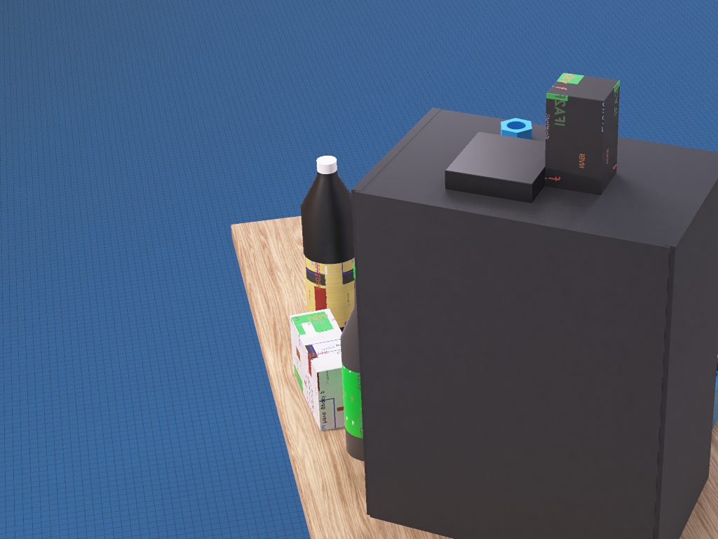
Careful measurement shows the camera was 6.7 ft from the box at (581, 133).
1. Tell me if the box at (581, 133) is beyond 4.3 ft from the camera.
yep
